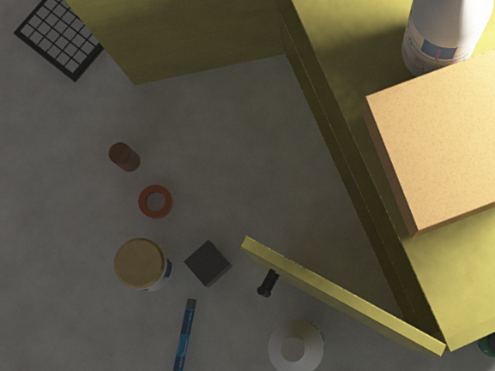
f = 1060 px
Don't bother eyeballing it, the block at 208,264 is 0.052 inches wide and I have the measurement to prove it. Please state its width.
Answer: That 0.052 inches doesn't fit this picture. I'd estimate 2 inches.
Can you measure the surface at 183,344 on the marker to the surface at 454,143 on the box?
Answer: 28.1 inches
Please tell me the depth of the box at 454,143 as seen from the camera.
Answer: 42.3 inches
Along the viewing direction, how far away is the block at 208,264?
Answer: 62.8 inches
